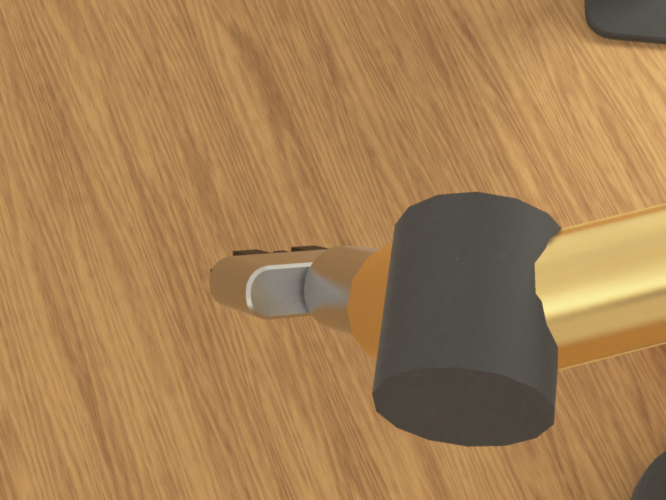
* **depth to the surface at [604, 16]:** 59.9 inches
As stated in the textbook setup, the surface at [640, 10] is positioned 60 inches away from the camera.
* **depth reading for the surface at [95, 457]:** 49.2 inches
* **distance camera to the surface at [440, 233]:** 29.3 inches
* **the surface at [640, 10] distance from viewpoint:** 60 inches
